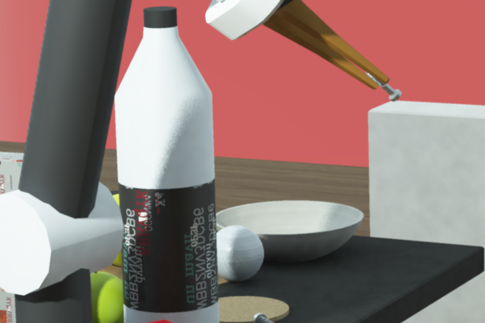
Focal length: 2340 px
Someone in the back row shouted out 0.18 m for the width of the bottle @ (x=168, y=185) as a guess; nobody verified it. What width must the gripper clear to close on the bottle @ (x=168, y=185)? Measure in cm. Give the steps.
Distance ≈ 211.3 cm
Opposite edges: (118, 181), (214, 178)
Apparent size = √((214 - 118)² + (181 - 178)²) = 96 px
Actual size = distance · apparent size / focal length = 211.3 · 96 / 2340 = 8.7 cm
